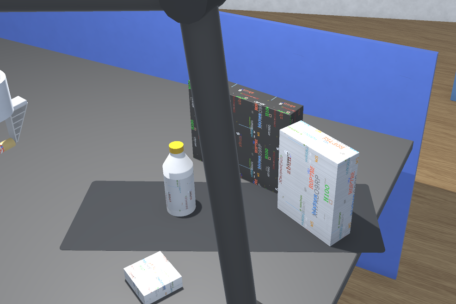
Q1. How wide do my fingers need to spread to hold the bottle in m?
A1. 0.062 m

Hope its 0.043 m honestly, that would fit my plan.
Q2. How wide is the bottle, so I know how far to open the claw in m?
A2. 0.062 m

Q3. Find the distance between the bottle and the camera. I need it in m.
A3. 1.113 m

